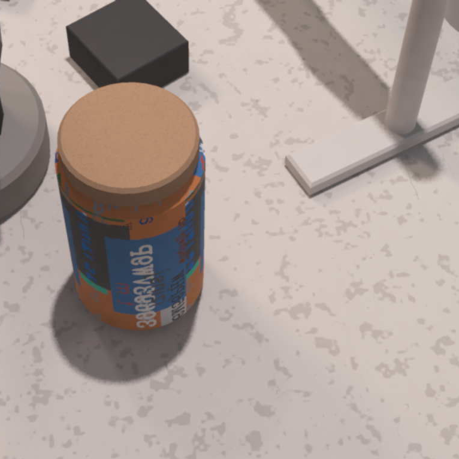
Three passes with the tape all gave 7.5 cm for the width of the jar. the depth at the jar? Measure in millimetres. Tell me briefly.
528 millimeters.
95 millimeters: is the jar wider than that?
No.
